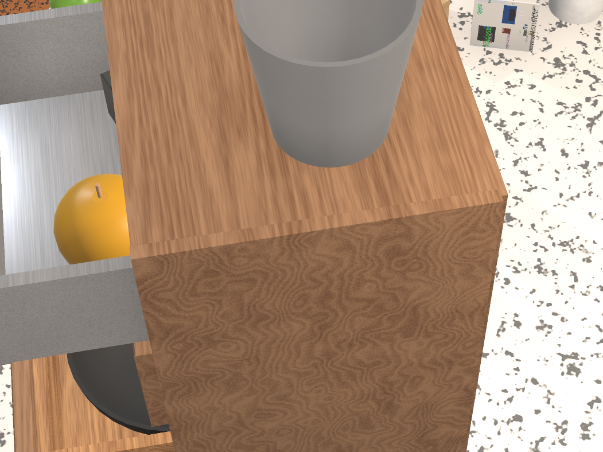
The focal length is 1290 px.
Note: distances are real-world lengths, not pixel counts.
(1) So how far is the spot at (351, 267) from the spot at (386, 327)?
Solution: 0.068 m
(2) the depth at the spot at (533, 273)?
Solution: 1.215 m
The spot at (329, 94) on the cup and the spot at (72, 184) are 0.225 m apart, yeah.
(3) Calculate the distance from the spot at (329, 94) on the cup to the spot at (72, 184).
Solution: 0.225 m
